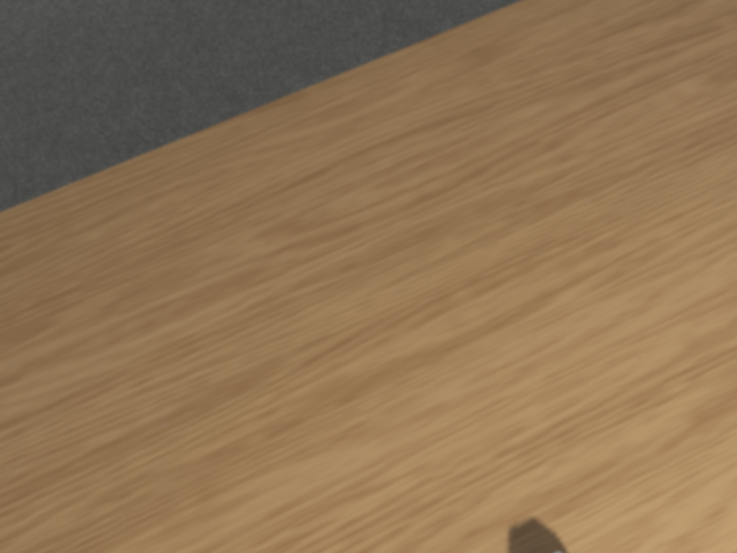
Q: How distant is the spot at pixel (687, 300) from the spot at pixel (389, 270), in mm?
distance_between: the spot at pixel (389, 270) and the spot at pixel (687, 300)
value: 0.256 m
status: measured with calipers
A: 256 mm
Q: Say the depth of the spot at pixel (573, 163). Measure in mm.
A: Approximately 535 mm
